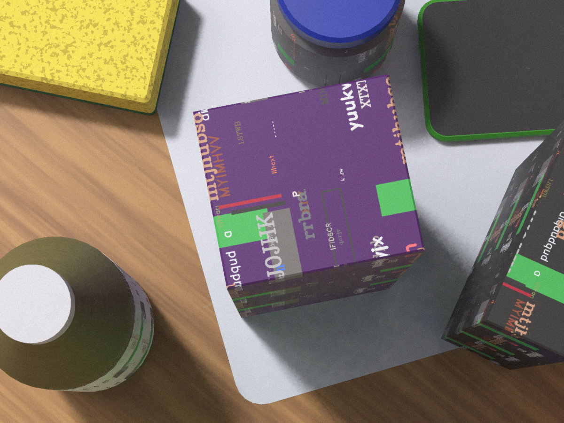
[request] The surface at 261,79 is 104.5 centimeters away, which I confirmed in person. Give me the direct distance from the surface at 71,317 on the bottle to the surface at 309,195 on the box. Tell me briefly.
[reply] 13.5 centimeters
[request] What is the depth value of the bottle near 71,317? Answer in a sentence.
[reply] It's 78.8 centimeters away.
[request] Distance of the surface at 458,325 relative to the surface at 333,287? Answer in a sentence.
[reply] It comes to 8.6 centimeters.
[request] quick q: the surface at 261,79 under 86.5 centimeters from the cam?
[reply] Nope.
